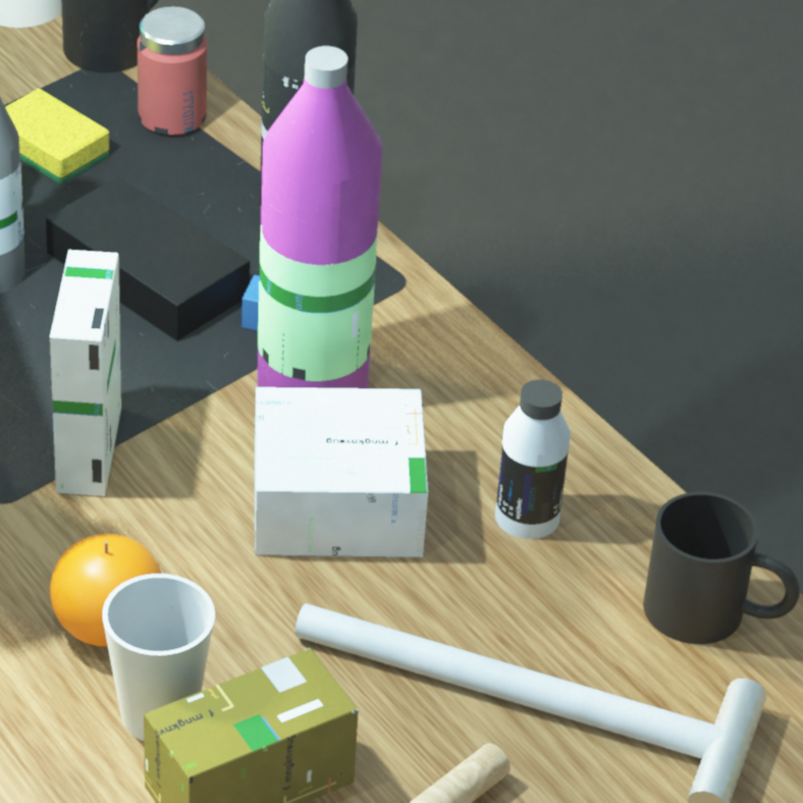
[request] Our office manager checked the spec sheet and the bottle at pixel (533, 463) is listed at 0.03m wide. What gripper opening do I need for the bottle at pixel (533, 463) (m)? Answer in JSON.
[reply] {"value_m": 0.03}
